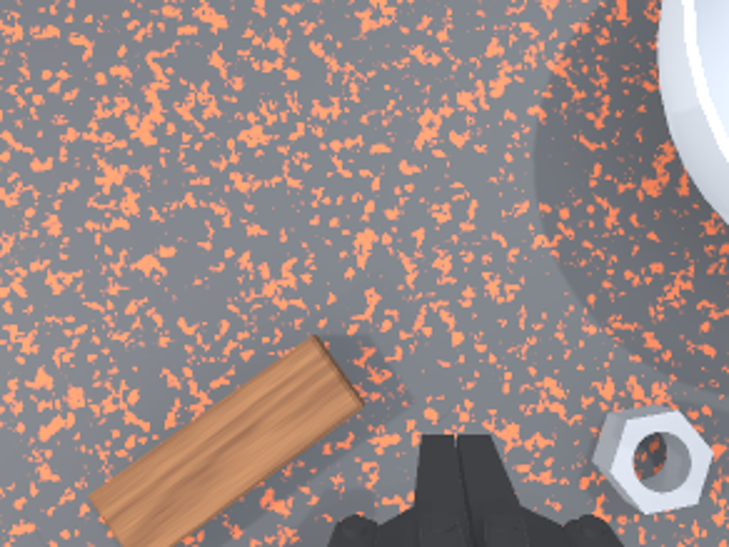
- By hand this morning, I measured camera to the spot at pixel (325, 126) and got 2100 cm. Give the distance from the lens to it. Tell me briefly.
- I think there's been a mix-up: it looks like 22.7 cm, not 2100 cm.
